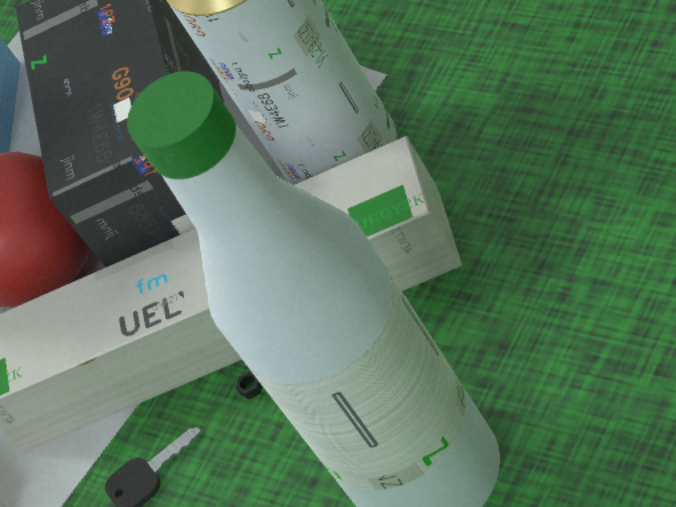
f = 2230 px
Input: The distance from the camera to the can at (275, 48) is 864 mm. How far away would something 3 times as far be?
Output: 2592 mm
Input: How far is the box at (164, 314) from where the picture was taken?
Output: 888 mm
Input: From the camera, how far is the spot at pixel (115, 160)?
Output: 891 mm
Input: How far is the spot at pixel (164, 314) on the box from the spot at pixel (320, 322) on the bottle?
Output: 176 mm
